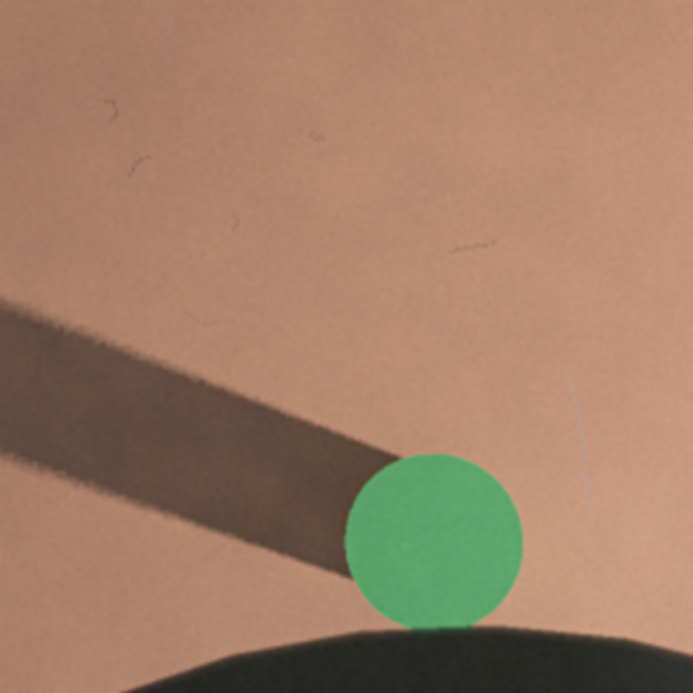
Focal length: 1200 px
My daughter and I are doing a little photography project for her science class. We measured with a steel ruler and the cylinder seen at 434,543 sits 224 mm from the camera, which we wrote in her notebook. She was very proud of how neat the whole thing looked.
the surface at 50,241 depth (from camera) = 321 mm
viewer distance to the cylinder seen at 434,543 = 224 mm
